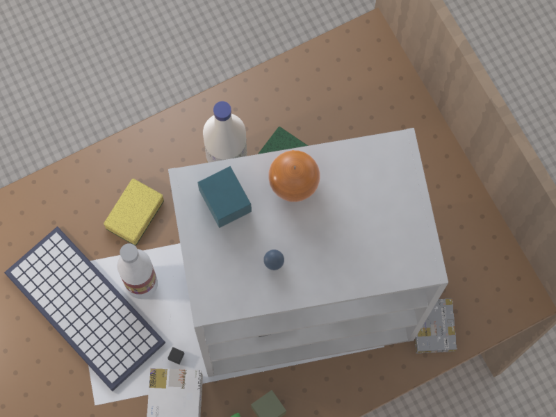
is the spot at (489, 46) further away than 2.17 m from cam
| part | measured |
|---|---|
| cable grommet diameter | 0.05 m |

yes

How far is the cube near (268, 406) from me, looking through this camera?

2.27 m

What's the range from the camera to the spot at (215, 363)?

2.32 m

